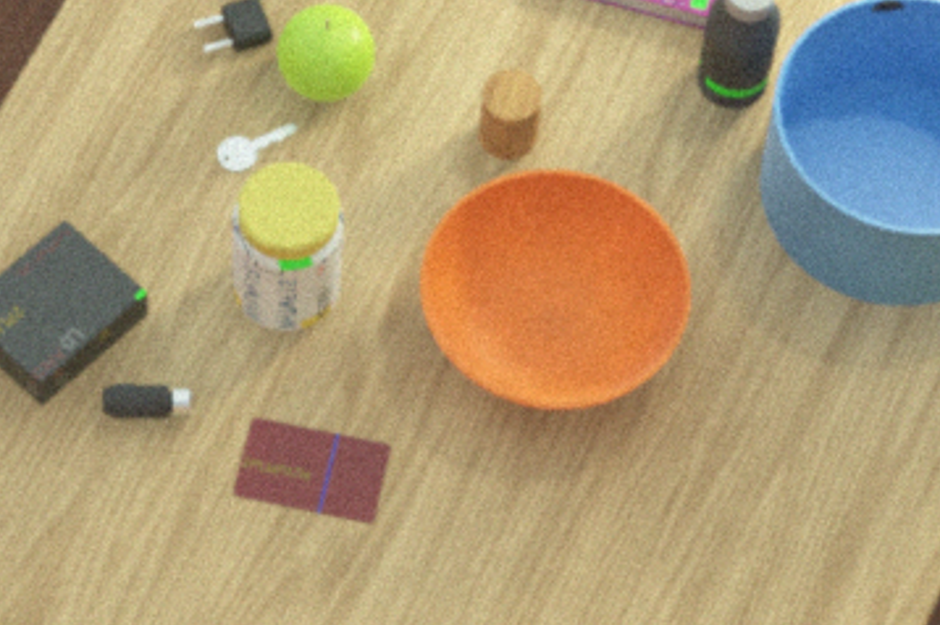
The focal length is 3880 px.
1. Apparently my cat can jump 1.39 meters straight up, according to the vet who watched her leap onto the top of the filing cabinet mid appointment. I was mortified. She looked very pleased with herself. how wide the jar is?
0.06 meters
